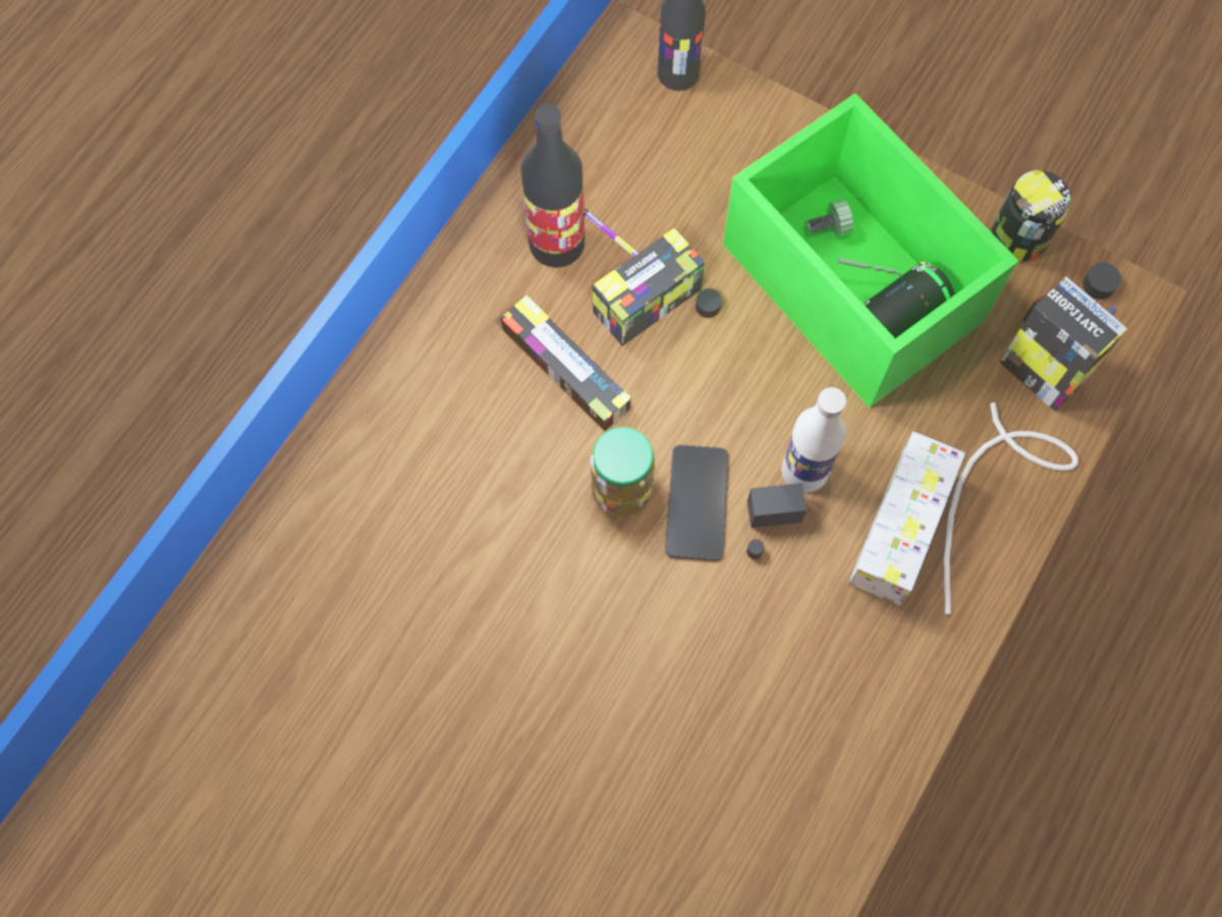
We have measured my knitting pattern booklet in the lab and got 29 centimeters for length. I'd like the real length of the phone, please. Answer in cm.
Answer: approximately 15 centimeters
